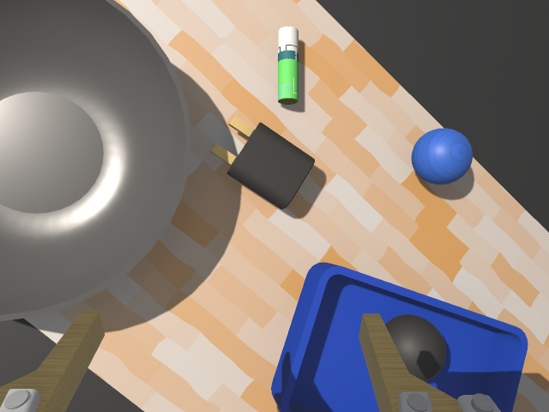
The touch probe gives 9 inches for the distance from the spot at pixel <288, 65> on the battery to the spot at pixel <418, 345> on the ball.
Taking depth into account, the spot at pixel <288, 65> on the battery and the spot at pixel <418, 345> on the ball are 9 inches apart.
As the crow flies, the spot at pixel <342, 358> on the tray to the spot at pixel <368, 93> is 9 inches.
